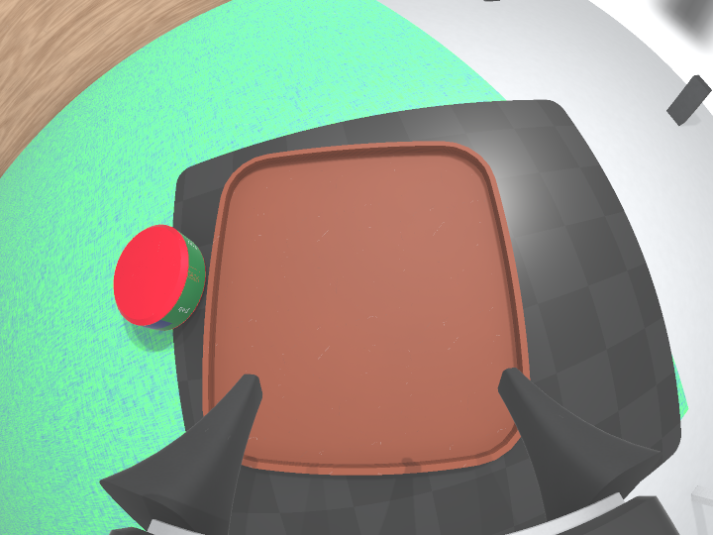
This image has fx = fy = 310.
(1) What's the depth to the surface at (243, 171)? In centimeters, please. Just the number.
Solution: 25.5
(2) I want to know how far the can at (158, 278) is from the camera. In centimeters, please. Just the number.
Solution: 20
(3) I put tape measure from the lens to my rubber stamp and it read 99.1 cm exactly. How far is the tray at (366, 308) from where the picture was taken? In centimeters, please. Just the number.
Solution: 21.4
